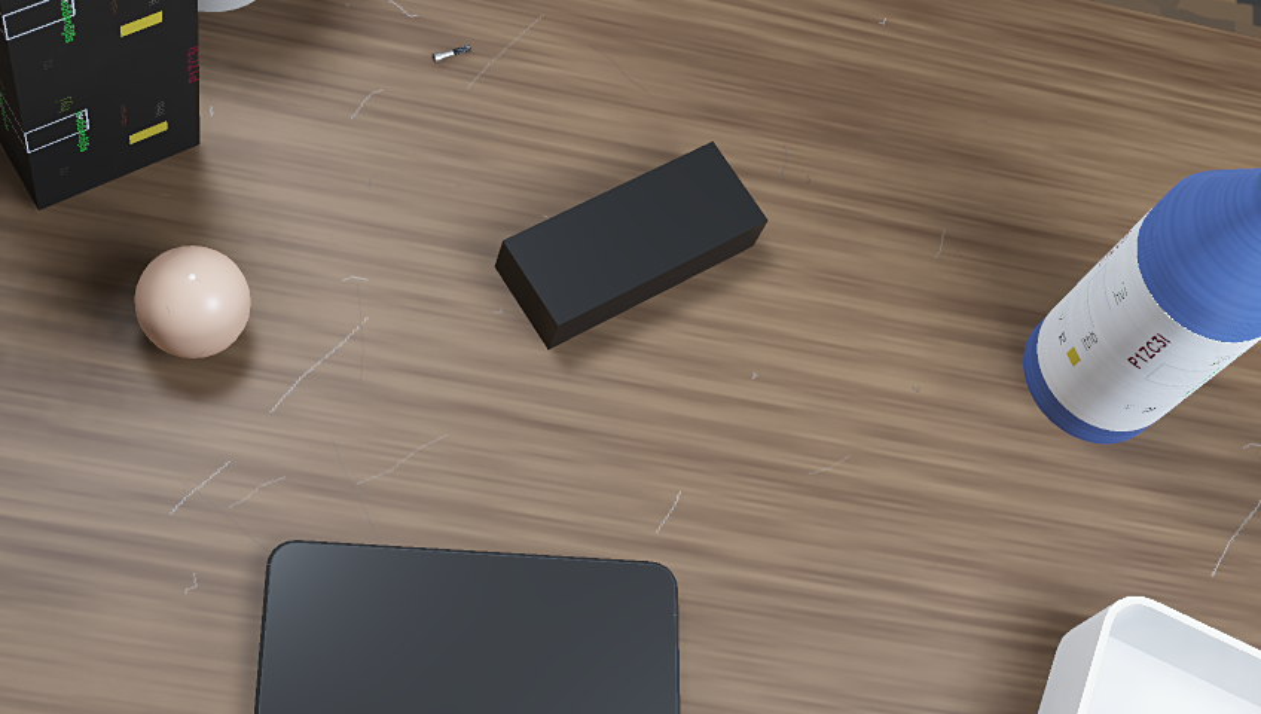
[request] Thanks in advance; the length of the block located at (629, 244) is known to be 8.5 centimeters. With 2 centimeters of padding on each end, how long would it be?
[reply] Going by the figure you gave, it's 12.5 centimeters.
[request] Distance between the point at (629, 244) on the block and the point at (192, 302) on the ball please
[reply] I get 13.9 centimeters.
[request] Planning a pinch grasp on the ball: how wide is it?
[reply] 3.2 centimeters wide.
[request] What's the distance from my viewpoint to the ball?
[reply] It's 51.6 centimeters away.
